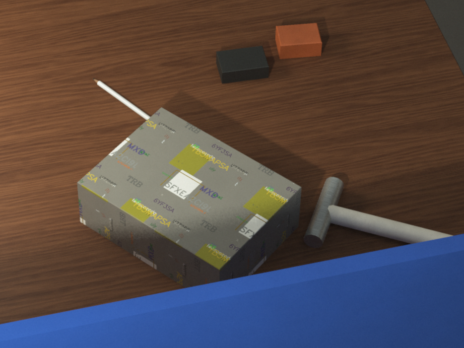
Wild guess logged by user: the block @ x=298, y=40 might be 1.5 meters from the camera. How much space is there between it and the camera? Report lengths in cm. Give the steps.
Actual size ≈ 6.8 cm
Opposite edges: (276, 42), (320, 39)
Size in pixels = √((320 - 276)² + (42 - 39)²) = 44 px
Focal length ≈ 1560 px
Depth = focal length · actual size / size in pixels = 1560 · 6.8 / 44 = 241.1 cm
